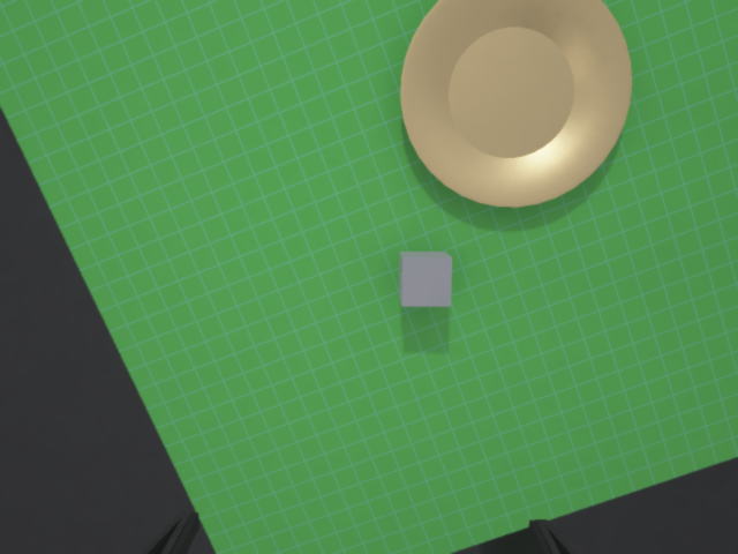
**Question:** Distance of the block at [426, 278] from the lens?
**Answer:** About 0.359 m.

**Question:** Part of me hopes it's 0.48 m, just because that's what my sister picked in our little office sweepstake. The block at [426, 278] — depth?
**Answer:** 0.359 m.

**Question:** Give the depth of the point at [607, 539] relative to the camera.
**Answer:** Maybe 1.402 m.

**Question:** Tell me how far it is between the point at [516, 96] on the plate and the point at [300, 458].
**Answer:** roughly 0.323 m

